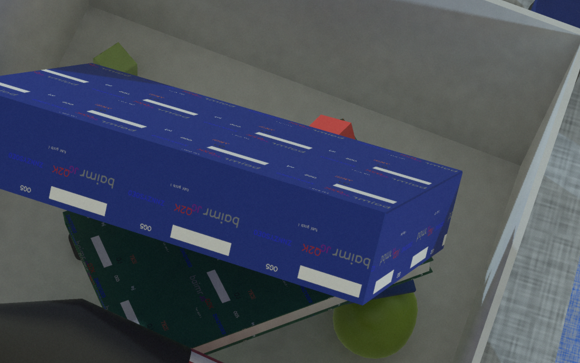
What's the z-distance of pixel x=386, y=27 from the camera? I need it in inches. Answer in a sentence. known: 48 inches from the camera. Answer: Pixel x=386, y=27 is at a depth of 48 inches.
